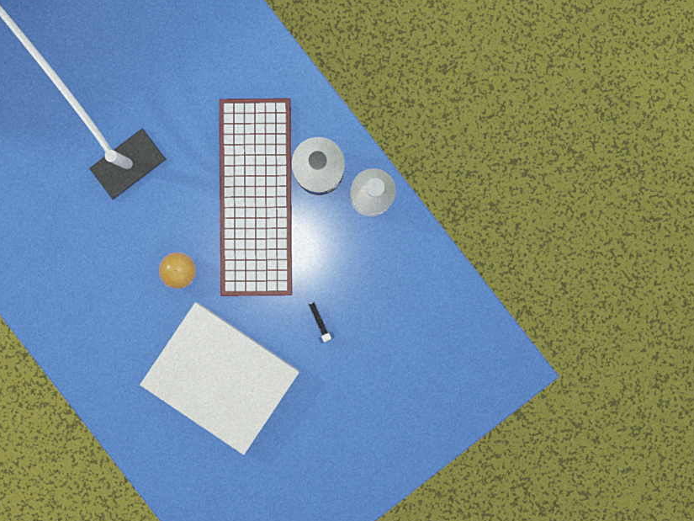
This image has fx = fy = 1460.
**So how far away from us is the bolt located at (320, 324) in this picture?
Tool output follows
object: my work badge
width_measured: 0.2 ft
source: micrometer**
Around 8.7 ft.

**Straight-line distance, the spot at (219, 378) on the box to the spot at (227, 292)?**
Around 0.5 ft.

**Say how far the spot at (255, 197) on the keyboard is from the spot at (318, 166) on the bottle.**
Around 1.1 ft.

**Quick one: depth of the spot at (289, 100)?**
Around 8.7 ft.

